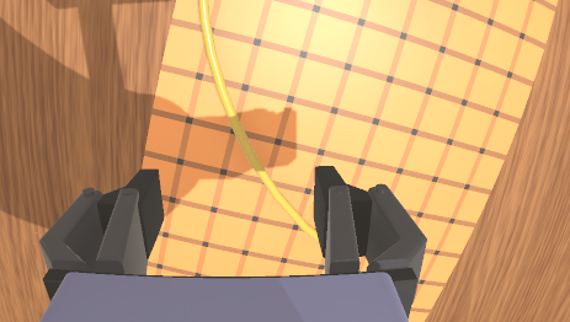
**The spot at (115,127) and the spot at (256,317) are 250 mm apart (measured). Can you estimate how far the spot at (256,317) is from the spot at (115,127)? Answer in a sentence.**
It comes to 250 mm.

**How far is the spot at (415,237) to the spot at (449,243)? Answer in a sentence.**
It comes to 264 mm.

